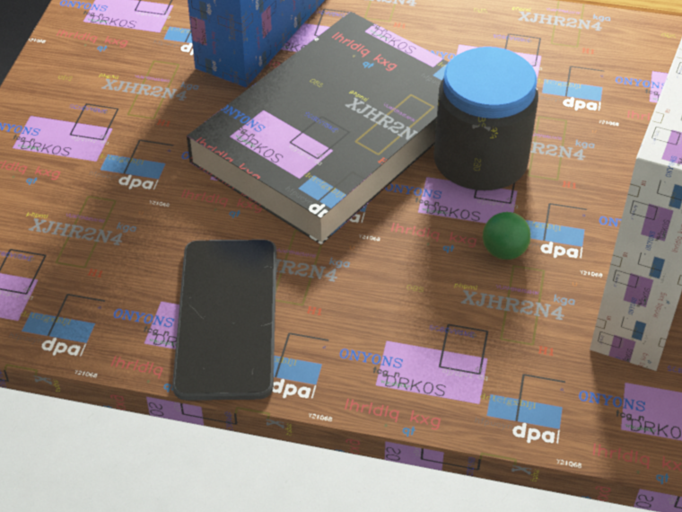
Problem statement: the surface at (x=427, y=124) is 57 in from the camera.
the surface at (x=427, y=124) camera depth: 57 in
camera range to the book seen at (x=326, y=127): 56.9 in
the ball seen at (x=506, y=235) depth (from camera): 52.5 in
